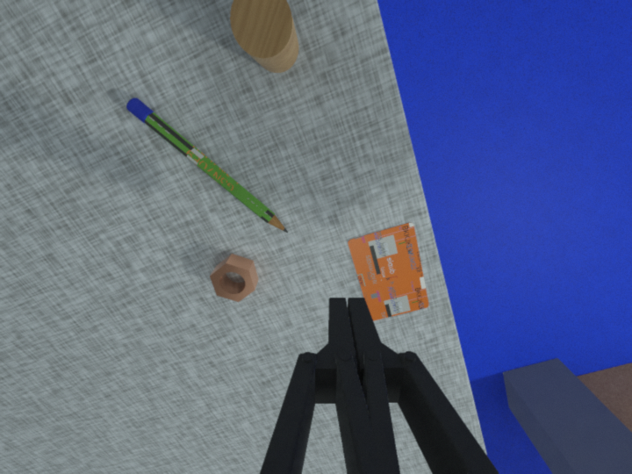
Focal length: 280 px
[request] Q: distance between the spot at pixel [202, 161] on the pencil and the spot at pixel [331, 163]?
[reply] around 90 millimeters
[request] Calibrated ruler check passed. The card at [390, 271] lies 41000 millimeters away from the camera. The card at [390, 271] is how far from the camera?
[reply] It looks closer to 240 millimeters, so I'd double-check that 41000 millimeters.
